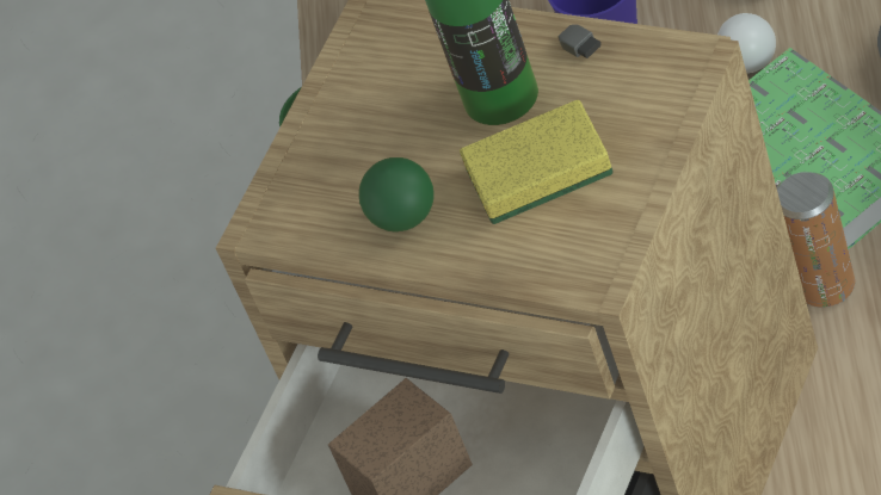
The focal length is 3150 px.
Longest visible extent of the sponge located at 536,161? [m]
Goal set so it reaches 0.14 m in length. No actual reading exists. 0.1 m
